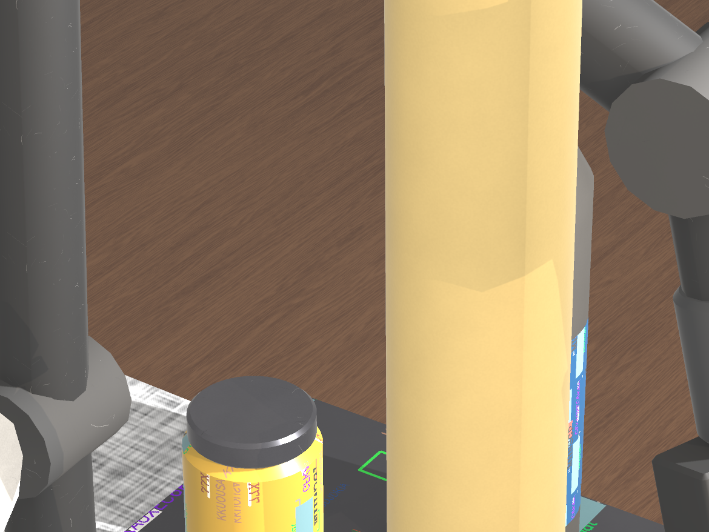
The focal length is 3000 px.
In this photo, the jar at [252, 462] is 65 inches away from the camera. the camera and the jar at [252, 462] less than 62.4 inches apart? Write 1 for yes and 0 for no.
0
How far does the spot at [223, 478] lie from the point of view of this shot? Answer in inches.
65.2
